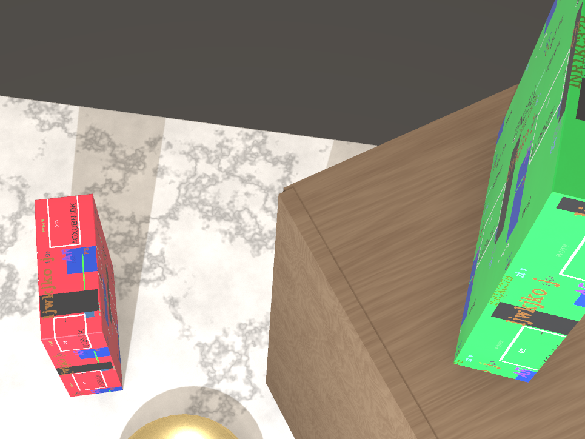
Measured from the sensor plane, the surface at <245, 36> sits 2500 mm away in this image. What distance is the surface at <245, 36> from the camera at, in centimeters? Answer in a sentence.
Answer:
The camera is separated from the surface at <245, 36> by 250 centimetres.
